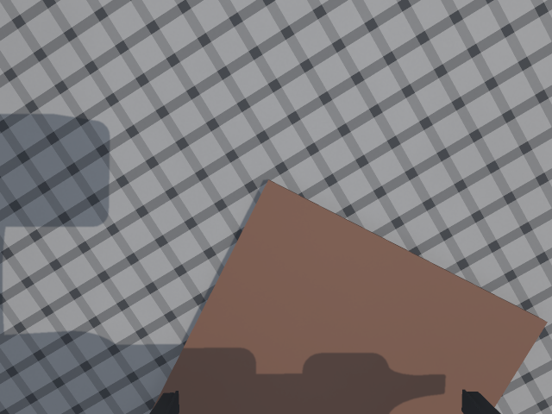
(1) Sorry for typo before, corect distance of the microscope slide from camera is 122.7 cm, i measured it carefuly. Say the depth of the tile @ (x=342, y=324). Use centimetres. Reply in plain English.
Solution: Roughly 12.1 cm from the viewpoint.
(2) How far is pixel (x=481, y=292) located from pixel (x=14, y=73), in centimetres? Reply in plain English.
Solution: About 15.5 cm apart.
